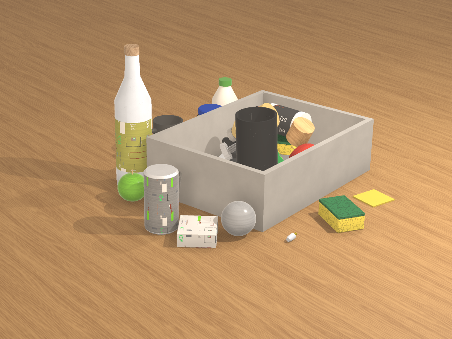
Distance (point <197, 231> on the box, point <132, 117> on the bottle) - 0.31 meters.
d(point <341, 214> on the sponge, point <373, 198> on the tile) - 0.17 meters.
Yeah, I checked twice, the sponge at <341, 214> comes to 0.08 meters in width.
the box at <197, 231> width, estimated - 0.07 meters.
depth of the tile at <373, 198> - 1.94 meters.
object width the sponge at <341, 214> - 0.08 meters.
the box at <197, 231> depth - 1.74 meters.
